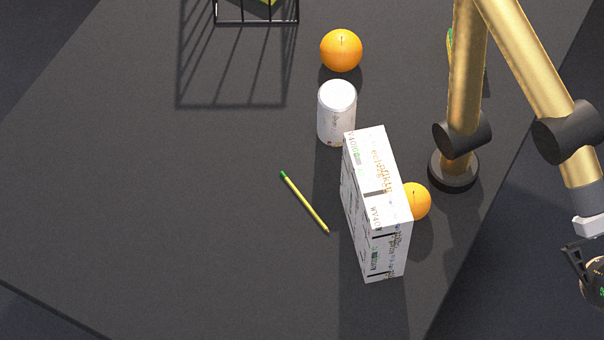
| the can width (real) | 0.07 m |
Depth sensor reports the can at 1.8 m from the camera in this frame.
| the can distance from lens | 1.8 m |
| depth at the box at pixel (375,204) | 1.62 m |
